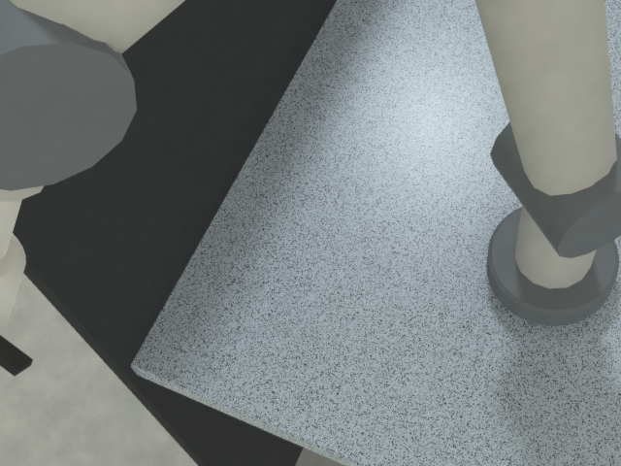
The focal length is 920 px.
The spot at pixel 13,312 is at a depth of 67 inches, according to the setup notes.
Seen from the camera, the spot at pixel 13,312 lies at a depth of 67 inches.
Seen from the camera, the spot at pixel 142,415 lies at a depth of 62 inches.
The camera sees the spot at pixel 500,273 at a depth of 30.7 inches.
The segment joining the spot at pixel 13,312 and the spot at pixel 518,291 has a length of 46.6 inches.
